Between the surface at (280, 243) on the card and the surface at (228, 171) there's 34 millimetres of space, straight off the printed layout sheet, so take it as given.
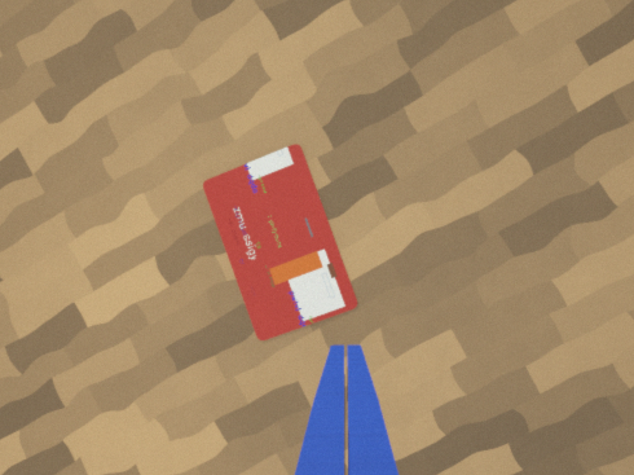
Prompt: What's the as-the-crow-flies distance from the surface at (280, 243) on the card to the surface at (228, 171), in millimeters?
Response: 34 millimetres.

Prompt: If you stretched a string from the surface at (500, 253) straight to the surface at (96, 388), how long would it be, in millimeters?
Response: 165 millimetres.

